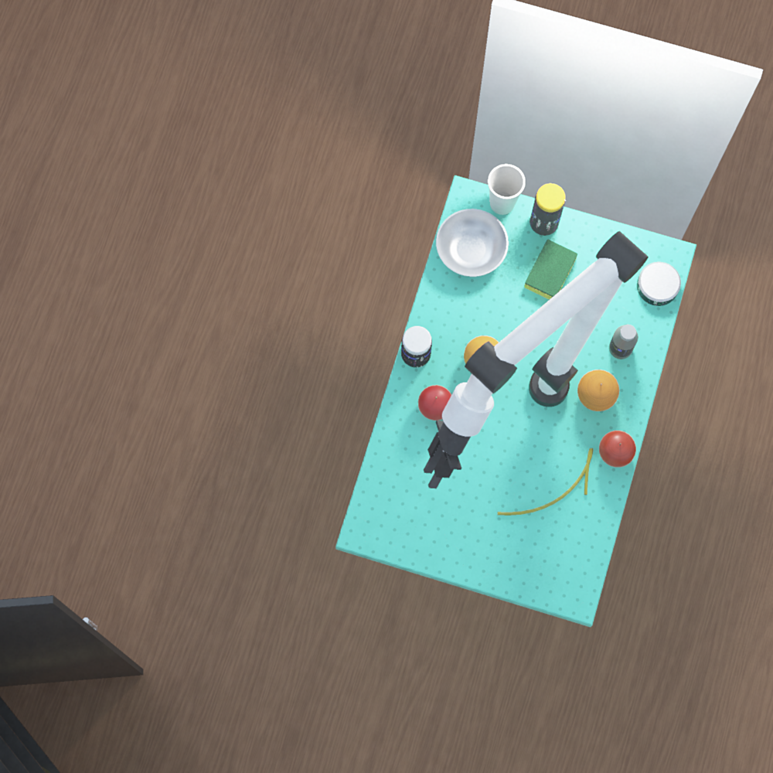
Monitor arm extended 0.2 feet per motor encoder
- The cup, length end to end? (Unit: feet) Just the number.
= 0.3
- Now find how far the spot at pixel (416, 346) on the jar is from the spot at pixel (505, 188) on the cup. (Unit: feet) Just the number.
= 1.4
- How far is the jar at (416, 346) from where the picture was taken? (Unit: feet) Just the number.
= 10.6
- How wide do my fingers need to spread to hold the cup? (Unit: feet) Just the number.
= 0.2
